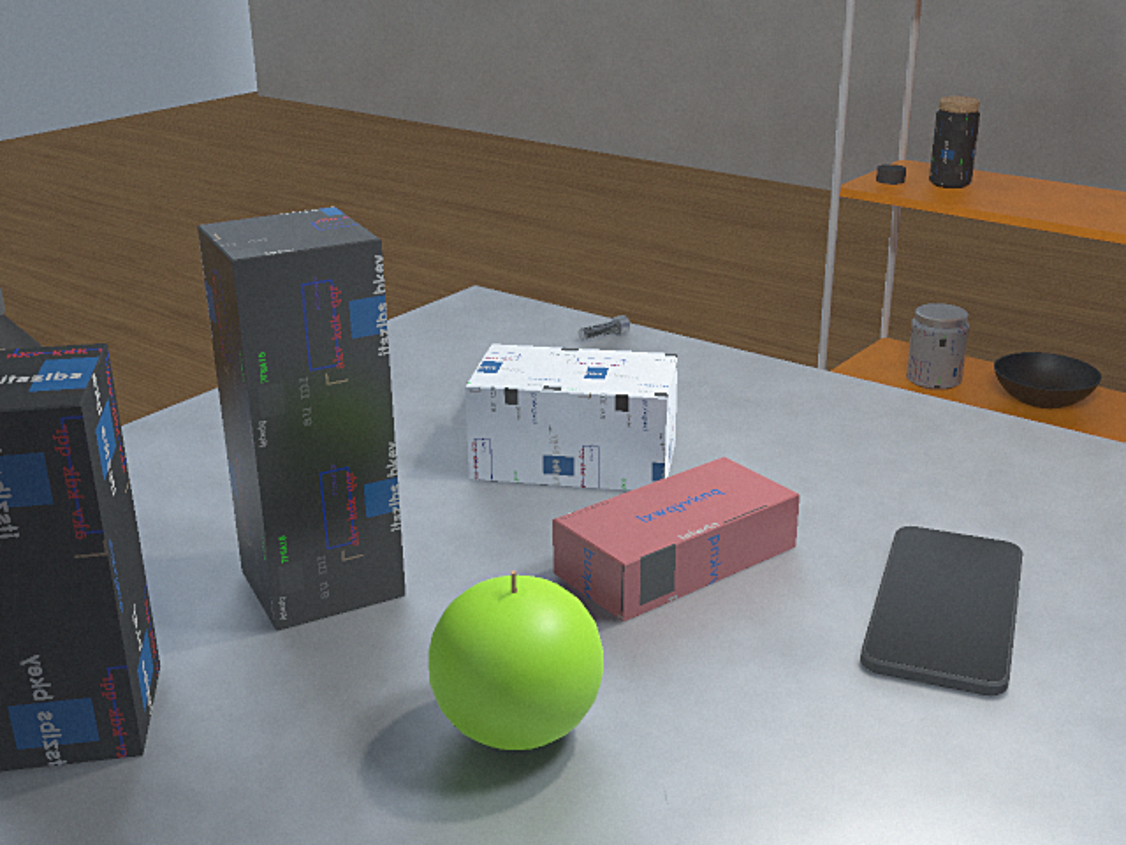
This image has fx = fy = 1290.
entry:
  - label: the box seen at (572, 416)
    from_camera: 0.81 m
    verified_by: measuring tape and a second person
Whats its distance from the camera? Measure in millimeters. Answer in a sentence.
Relative to the camera, the box seen at (572, 416) sits at a depth of 810 millimetres.
